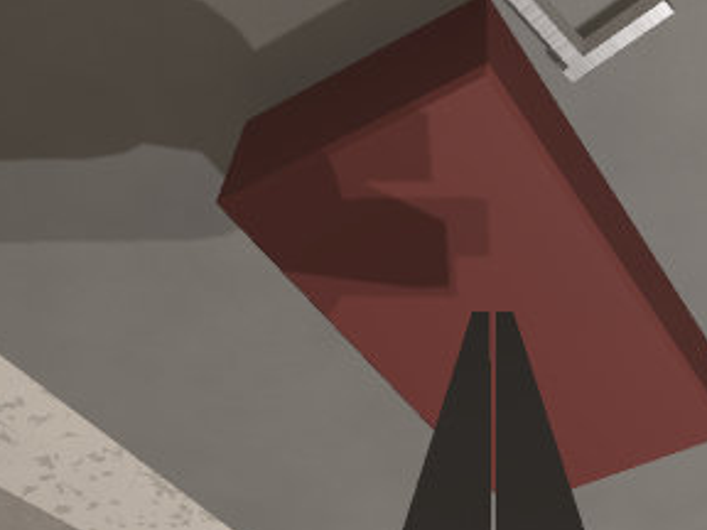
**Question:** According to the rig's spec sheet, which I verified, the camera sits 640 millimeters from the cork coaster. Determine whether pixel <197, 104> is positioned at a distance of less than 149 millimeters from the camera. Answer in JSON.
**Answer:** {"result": false}

